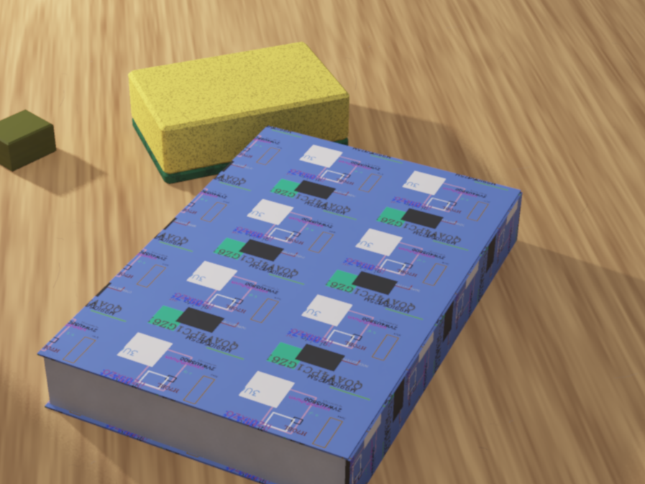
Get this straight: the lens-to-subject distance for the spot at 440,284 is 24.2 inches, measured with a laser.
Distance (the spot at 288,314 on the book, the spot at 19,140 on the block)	8.9 inches.
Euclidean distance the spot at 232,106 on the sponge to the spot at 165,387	8.9 inches.
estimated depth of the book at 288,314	23.4 inches.
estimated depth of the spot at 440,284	24.2 inches.
